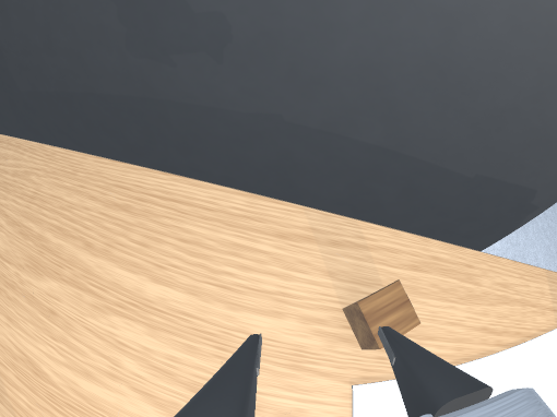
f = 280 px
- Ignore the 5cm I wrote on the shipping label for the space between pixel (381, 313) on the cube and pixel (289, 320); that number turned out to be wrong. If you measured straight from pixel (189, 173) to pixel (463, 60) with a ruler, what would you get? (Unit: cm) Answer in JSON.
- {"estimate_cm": 61.1}
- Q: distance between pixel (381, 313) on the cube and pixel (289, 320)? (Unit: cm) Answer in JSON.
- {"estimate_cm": 7.5}
